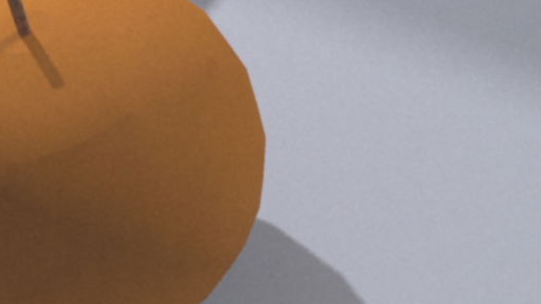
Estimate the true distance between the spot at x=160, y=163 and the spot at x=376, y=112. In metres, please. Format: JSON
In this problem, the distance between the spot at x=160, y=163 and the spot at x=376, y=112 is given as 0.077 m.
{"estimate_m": 0.077}
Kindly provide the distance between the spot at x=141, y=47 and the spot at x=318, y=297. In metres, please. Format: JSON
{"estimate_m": 0.063}
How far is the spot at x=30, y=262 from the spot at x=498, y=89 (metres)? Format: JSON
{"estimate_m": 0.108}
